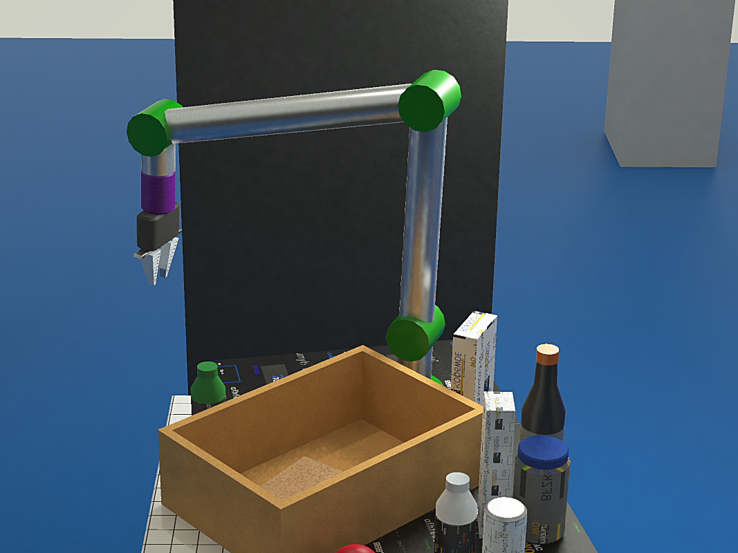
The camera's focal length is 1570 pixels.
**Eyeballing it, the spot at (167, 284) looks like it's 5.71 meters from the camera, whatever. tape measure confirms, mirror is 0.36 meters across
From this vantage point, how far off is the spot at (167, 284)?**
It's 4.45 meters away.

